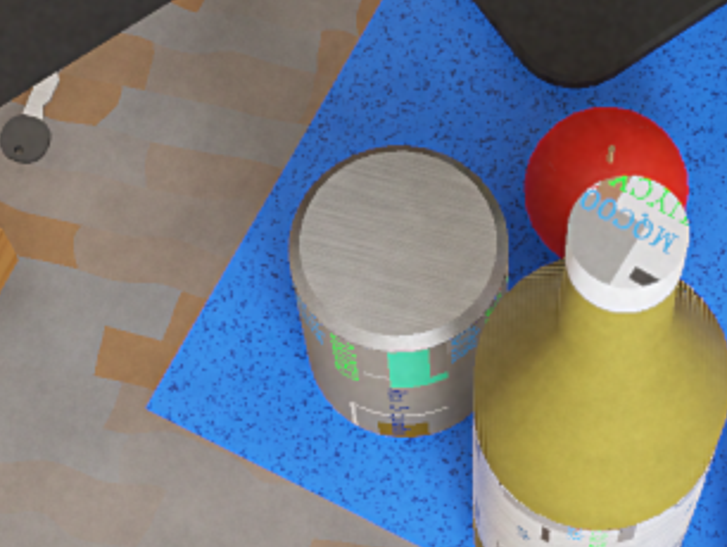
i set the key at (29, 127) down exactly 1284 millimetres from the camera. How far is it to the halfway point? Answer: Going by the figure you gave, it's 642 millimetres.
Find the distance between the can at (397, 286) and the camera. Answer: Measured from the camera, the can at (397, 286) is 1084 millimetres away.
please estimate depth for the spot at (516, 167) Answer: The depth at the spot at (516, 167) is 1267 millimetres.
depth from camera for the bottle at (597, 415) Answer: The depth of the bottle at (597, 415) is 900 millimetres.
